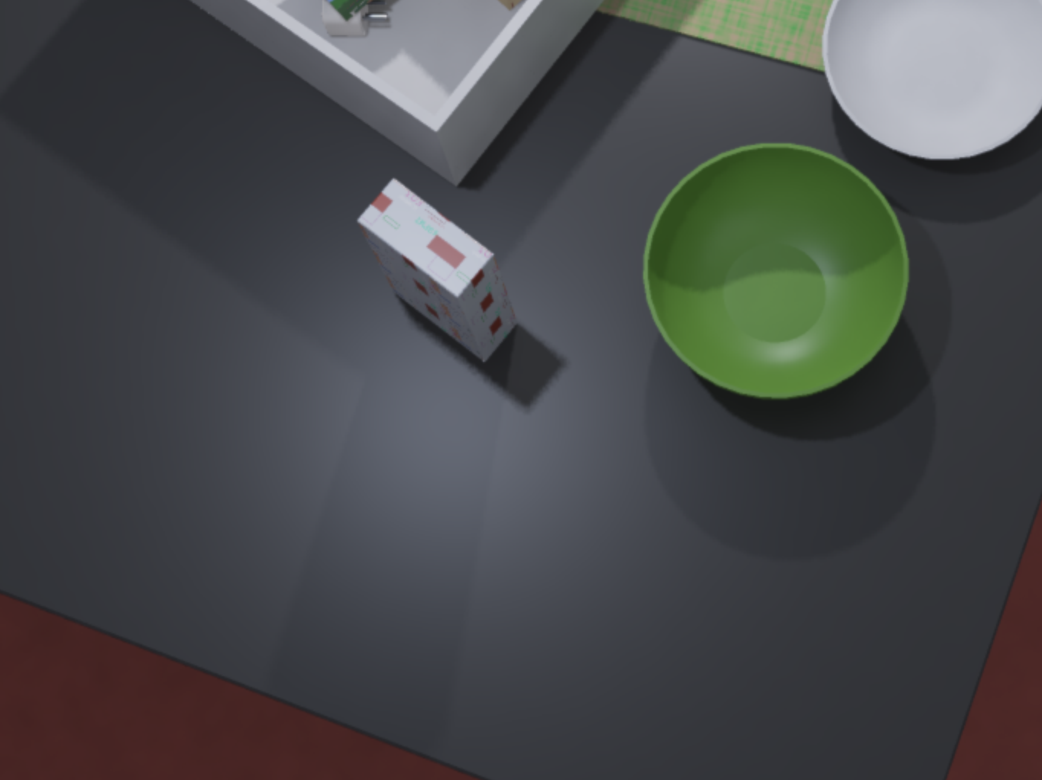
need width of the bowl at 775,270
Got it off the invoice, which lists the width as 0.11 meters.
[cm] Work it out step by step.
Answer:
Physical span = 11.0 cm, as given
There's nothing to calculate: the width is 11.0 cm.
